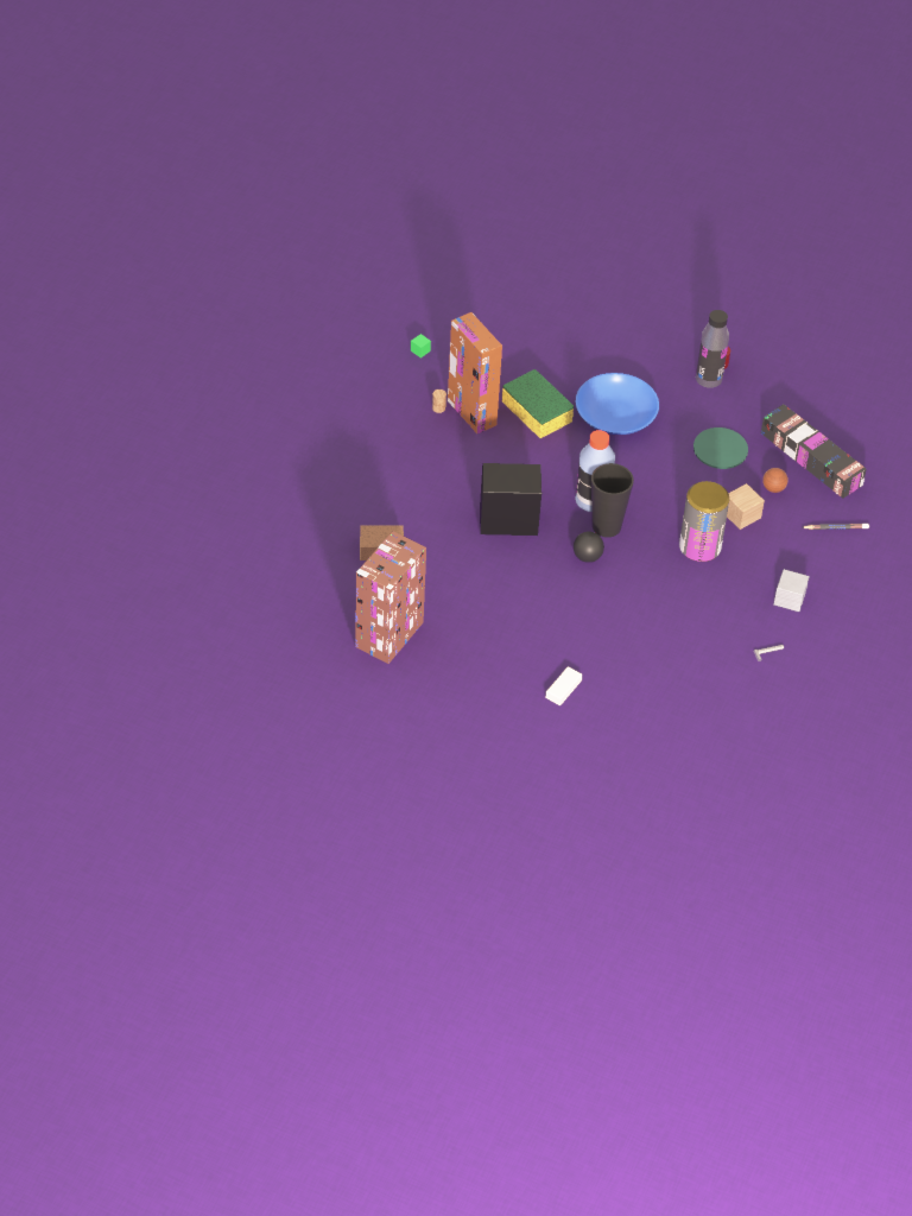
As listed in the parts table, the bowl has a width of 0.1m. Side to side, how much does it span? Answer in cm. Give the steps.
Real size ~ 10.0 cm (your figure)
No estimate is needed, so the answer is 10.0 cm.
